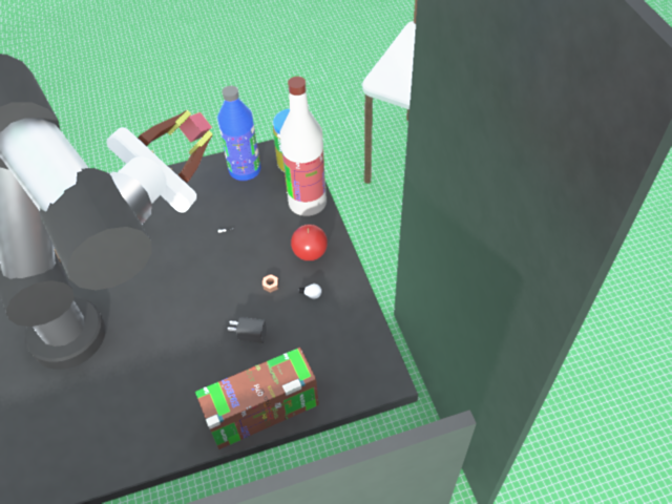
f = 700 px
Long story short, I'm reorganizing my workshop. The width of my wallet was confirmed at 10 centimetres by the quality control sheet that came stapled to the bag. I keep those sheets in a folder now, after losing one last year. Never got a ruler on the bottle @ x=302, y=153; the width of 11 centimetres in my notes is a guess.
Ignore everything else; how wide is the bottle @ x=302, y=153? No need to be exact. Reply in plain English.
My estimate is 7 centimetres.
